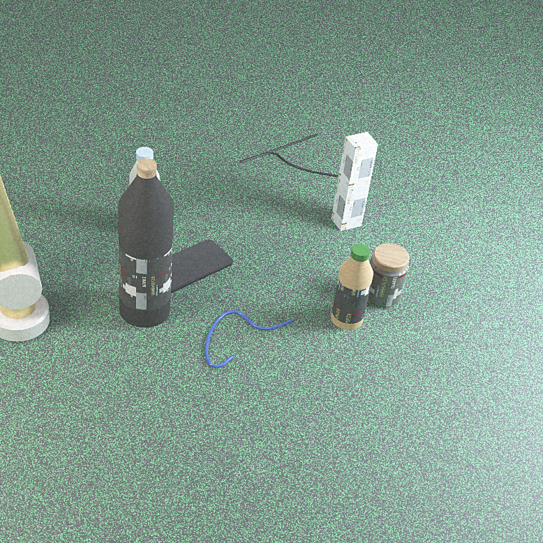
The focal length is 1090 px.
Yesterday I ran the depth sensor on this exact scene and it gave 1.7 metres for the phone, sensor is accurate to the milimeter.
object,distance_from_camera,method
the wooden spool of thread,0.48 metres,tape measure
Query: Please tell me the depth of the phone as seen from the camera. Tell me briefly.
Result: That's given as 1.7 metres.
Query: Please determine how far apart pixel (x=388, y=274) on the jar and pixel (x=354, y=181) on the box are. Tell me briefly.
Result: Straight line: 0.2 metres.
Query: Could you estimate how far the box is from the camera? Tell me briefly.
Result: Depth: 1.7 metres.
